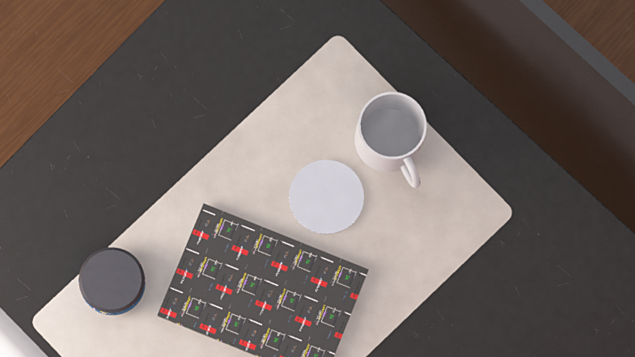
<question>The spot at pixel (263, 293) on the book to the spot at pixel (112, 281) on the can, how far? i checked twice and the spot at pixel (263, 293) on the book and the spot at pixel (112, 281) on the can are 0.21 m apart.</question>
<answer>Straight line: 0.21 m.</answer>
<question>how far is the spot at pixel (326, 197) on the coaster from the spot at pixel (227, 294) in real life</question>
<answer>Straight line: 0.19 m.</answer>
